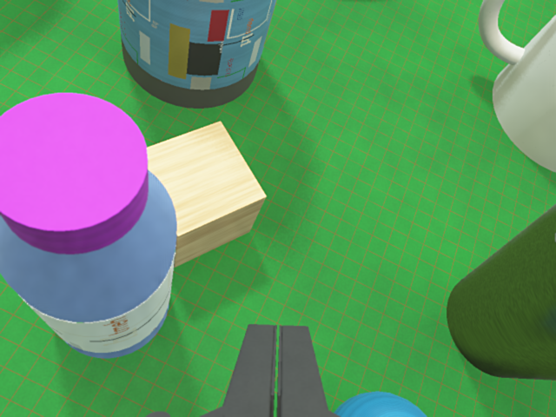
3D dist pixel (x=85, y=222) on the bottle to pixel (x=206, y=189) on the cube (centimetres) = 9.3
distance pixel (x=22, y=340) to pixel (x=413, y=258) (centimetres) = 17
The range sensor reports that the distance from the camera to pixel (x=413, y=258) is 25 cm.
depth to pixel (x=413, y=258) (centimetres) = 25
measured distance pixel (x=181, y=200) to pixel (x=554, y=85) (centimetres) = 21.3
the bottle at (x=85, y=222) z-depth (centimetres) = 9.5
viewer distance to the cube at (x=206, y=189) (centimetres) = 19.5
